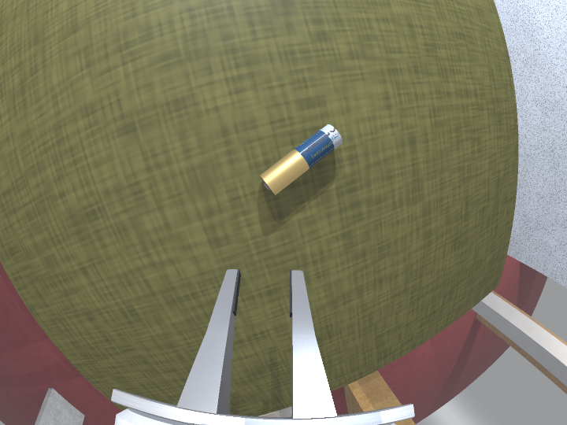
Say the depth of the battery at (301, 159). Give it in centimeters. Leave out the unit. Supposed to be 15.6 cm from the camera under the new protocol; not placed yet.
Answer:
17.2
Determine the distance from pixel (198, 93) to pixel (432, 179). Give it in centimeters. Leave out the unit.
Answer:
23.7
